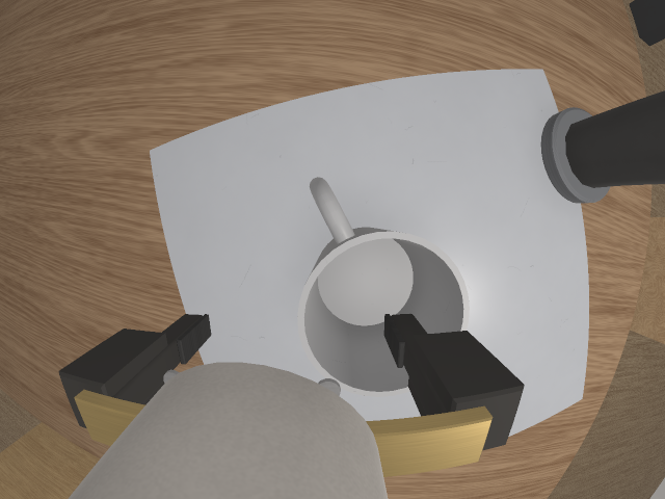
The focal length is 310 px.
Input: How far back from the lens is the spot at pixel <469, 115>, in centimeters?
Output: Roughly 21.8 centimeters
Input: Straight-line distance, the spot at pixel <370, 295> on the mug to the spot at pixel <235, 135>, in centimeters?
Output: Roughly 16.4 centimeters
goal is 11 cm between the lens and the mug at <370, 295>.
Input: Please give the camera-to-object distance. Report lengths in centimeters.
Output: Roughly 22.8 centimeters
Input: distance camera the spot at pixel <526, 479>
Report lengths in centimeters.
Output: Roughly 25.3 centimeters
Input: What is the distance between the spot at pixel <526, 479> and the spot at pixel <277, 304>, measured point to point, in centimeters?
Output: Roughly 38.1 centimeters
